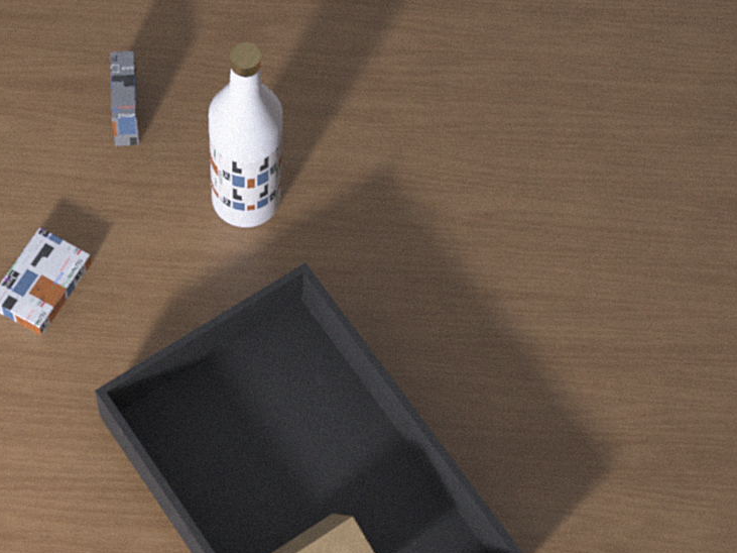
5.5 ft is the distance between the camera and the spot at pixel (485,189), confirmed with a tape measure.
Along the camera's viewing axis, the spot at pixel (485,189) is 5.5 ft out.
